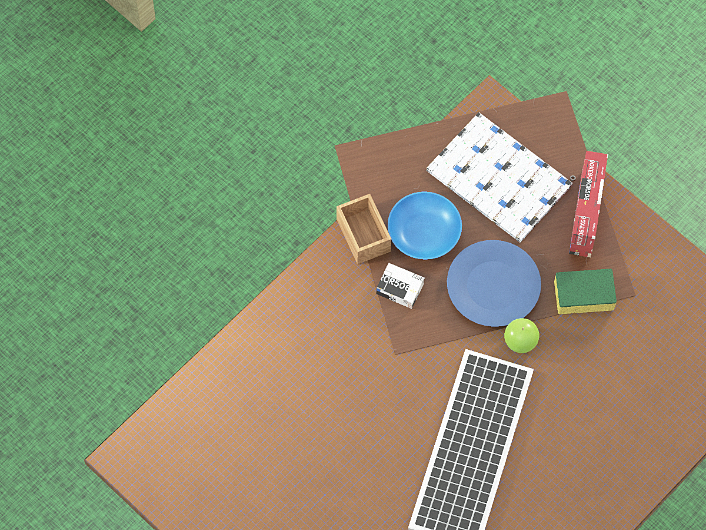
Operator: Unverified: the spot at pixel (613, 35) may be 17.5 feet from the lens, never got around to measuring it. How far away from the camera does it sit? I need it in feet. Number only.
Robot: 18.7
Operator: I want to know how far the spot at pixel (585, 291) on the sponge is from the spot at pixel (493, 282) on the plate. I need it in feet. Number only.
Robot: 0.6
